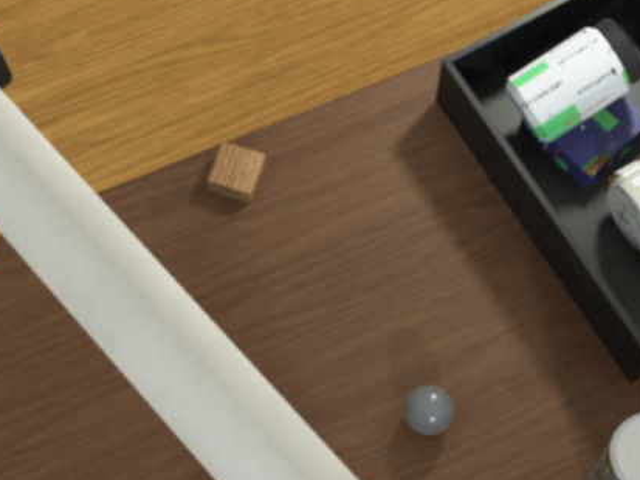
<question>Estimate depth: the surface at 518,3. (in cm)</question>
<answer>244.1 centimeters</answer>
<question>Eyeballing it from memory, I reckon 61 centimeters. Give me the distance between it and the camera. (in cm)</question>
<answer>244.1 centimeters</answer>
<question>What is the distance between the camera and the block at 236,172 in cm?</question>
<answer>155.3 centimeters</answer>
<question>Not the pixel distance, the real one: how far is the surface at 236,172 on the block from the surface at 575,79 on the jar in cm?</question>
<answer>29.3 centimeters</answer>
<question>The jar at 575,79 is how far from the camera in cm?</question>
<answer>149.9 centimeters</answer>
